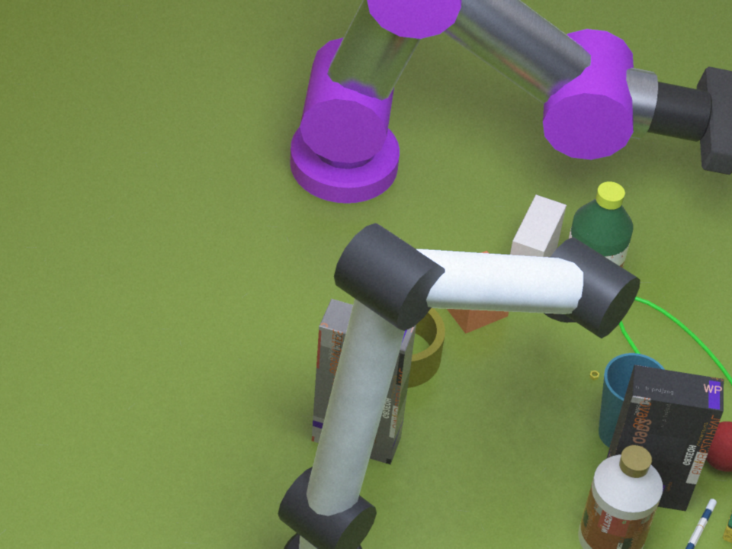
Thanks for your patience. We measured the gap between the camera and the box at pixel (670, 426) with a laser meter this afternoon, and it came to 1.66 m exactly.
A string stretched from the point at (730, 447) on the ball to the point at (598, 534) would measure 0.19 m.
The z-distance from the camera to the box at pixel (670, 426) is 1.66 m.
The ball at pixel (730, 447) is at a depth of 1.76 m.
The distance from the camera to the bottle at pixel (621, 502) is 1.64 m.
